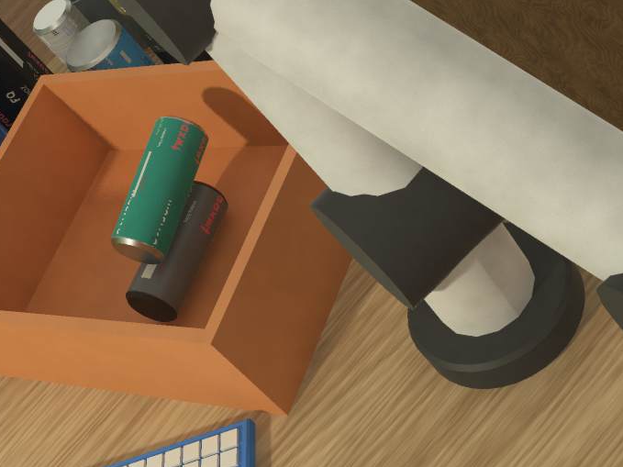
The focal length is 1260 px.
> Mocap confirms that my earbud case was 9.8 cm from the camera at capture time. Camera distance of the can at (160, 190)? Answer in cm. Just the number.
114.6
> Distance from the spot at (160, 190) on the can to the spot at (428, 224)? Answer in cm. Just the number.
37
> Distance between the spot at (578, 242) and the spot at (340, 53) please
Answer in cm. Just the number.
17.9
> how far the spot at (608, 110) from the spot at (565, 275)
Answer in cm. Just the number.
81.6
